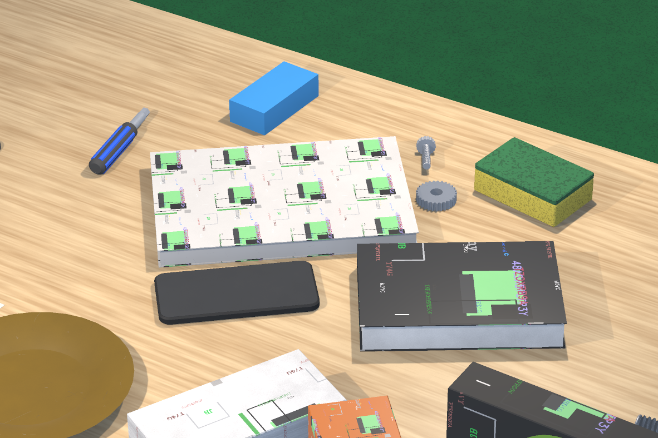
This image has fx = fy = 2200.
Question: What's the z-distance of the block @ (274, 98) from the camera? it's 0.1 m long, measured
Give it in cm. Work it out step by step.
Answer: True size ~ 10.0 cm (given)
Opposite edges: (237, 124), (311, 71)
Size in pixels = sqrt((311 - 237)**2 + (124 - 71)**2) = 91 px
Depth = focal length * true size / size in pixels = 2200 * 10.0 / 91 = 241.8 cm
